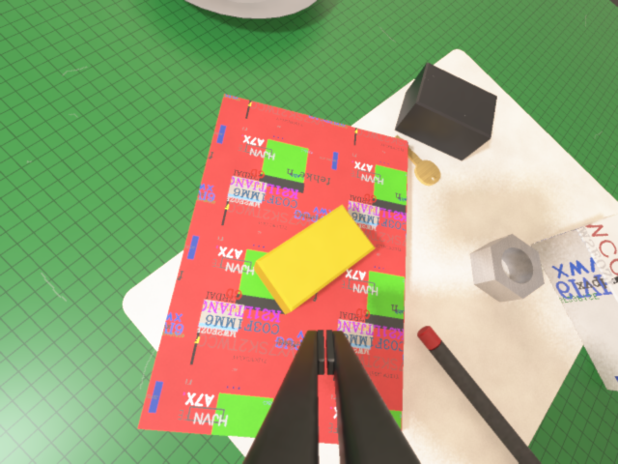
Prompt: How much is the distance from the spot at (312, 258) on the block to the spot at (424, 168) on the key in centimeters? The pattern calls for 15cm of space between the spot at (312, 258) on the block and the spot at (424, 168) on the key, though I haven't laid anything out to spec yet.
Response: 13.3 centimetres

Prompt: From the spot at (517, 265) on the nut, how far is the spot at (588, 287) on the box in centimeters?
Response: 4.4 centimetres

